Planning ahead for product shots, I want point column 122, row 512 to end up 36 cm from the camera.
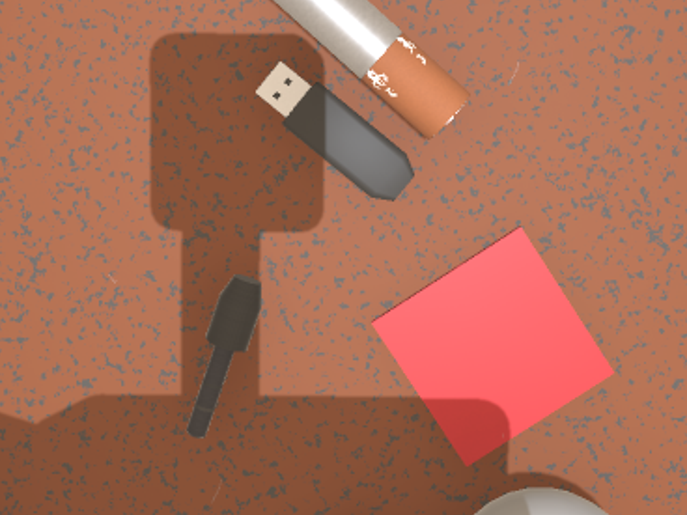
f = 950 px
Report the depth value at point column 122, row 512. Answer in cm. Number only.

30.5

